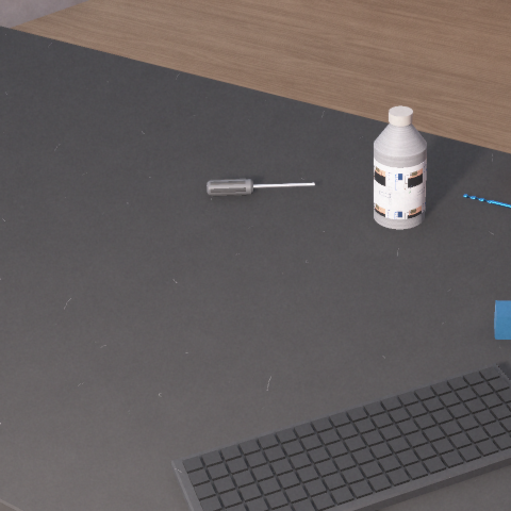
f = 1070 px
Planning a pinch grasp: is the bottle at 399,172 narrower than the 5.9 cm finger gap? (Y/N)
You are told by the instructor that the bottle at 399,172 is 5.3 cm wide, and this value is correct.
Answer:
Y
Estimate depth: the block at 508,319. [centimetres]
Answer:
Approx. 94.9 cm
